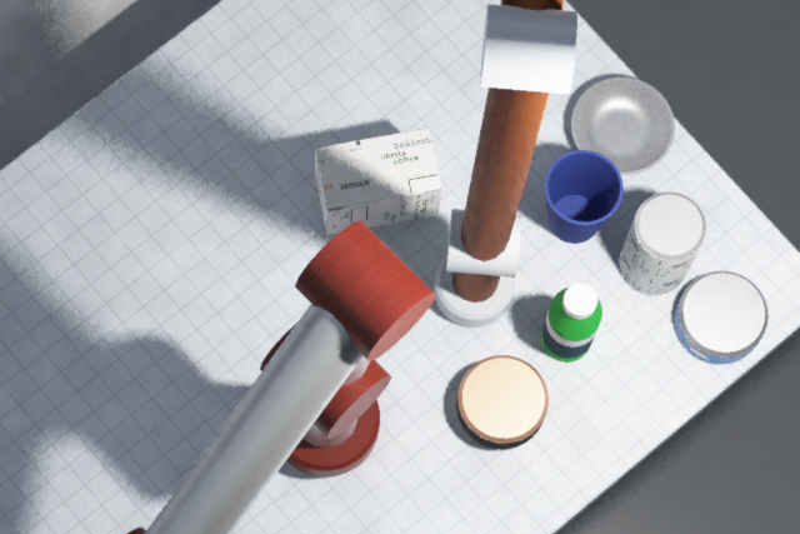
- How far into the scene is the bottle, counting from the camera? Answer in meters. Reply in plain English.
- Roughly 2.22 meters.
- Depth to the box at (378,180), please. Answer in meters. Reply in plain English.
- Its depth is about 2.28 meters.
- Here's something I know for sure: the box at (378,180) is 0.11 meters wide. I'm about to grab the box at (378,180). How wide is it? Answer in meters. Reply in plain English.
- 0.11 meters wide.
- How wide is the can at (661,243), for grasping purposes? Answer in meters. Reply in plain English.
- 0.06 meters
